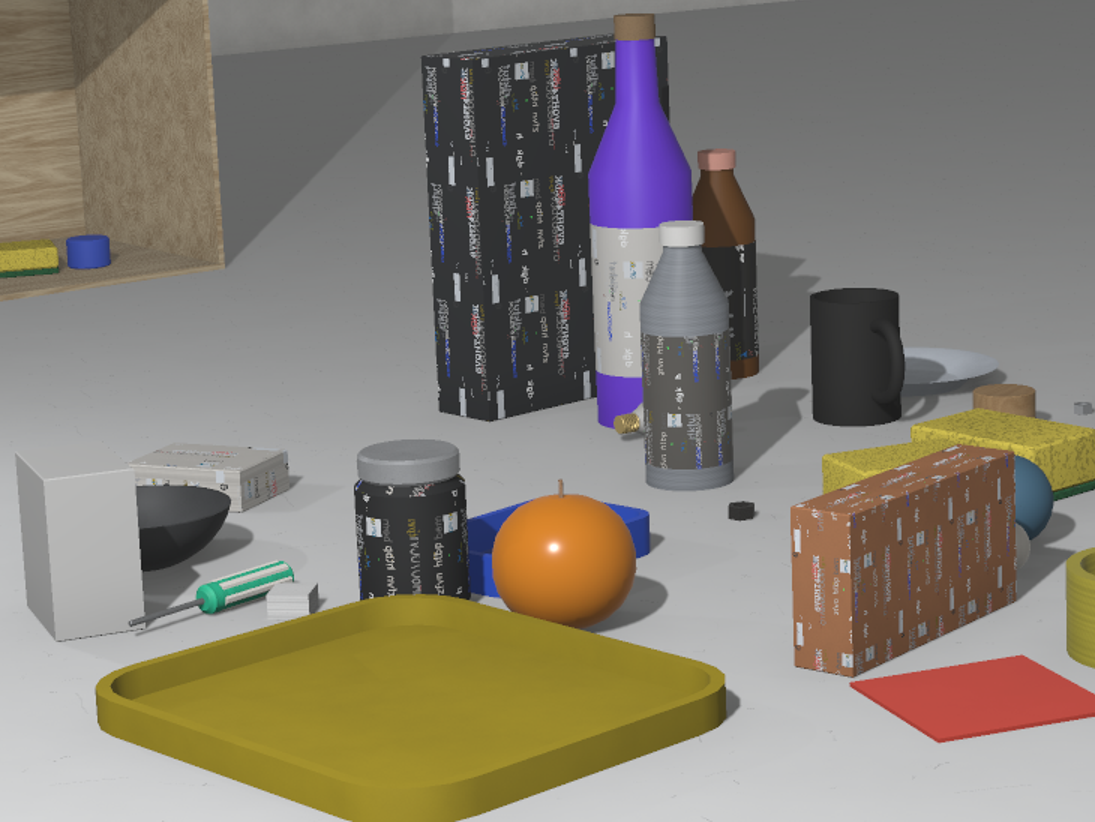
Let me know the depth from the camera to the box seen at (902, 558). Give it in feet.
I'd estimate 5.1 feet.
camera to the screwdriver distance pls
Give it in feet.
About 5.6 feet from the camera.
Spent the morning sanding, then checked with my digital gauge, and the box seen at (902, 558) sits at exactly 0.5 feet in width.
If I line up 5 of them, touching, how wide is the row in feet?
That would be 2.5 feet.
